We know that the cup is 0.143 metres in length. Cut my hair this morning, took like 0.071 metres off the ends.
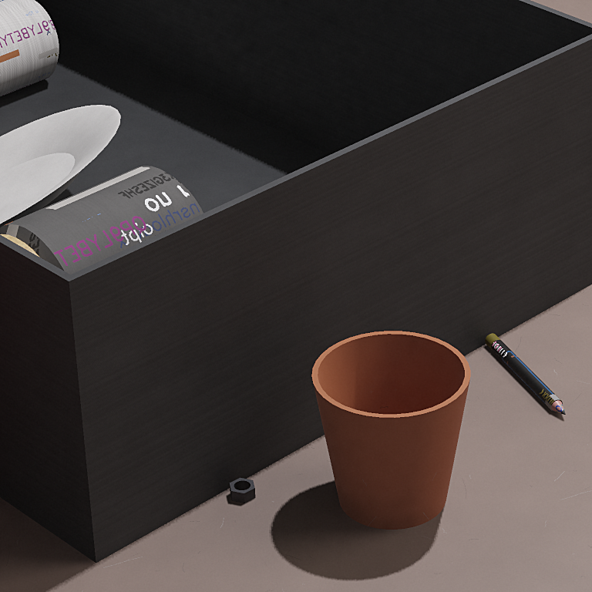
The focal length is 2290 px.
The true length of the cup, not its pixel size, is 0.143 metres.
